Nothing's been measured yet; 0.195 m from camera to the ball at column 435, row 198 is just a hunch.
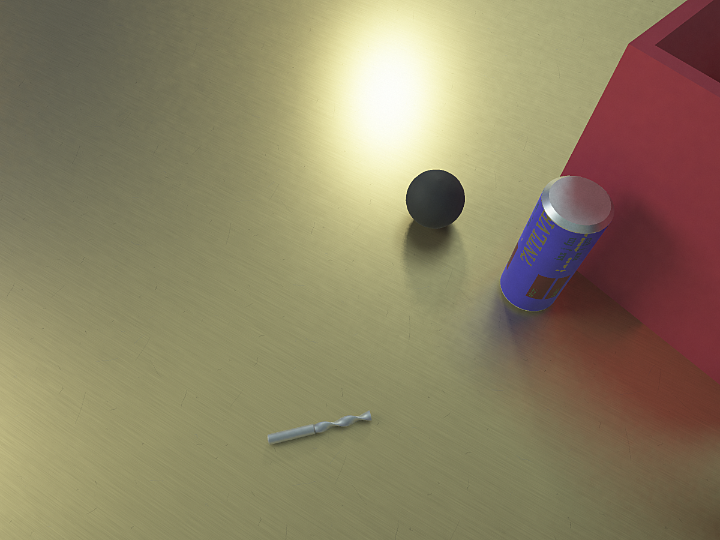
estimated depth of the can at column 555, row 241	0.41 m
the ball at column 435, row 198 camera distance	0.506 m
